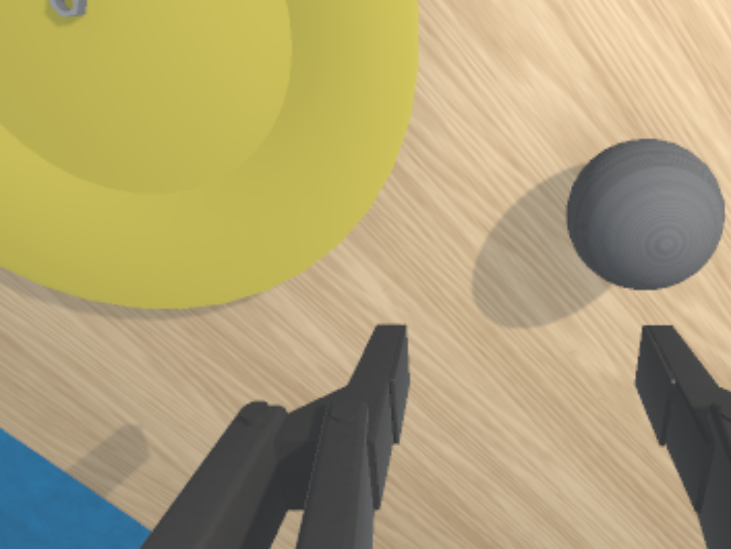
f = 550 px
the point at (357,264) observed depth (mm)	254
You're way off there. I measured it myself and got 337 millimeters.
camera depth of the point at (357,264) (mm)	337
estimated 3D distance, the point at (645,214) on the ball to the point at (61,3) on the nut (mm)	296
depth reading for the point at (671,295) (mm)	307
